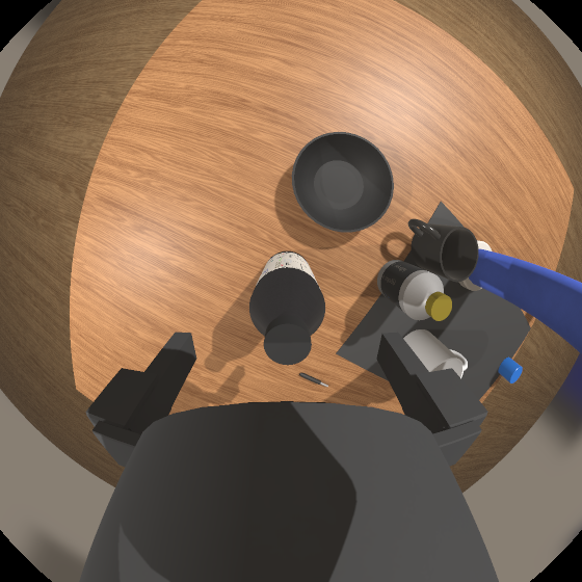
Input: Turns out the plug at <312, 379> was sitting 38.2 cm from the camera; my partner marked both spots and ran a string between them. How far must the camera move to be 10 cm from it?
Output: 28.2 cm
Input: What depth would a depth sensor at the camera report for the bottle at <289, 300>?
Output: 16.8 cm
